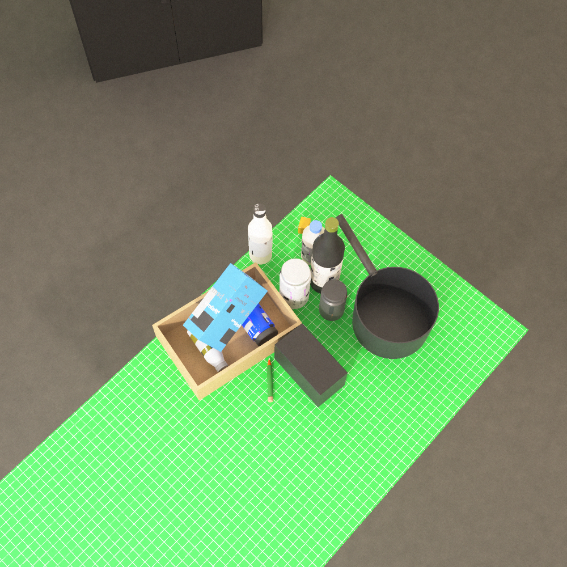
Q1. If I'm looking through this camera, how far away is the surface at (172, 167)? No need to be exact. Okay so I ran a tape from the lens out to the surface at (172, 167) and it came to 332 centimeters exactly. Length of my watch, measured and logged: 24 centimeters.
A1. 332 centimeters.

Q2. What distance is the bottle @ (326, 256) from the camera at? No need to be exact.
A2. 190 centimeters from the camera.

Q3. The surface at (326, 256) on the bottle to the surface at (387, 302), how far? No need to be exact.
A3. It comes to 26 centimeters.

